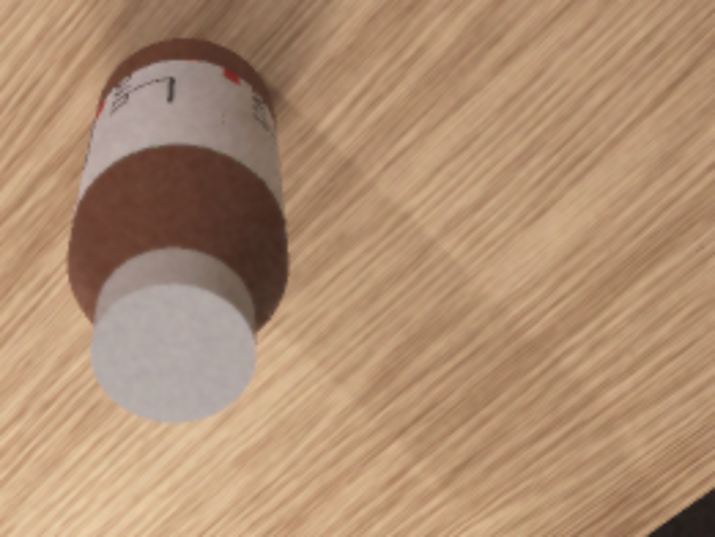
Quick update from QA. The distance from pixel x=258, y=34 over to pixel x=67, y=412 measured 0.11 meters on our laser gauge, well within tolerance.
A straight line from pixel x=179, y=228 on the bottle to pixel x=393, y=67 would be 0.089 meters long.
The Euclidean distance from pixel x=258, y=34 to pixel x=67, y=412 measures 0.11 meters.
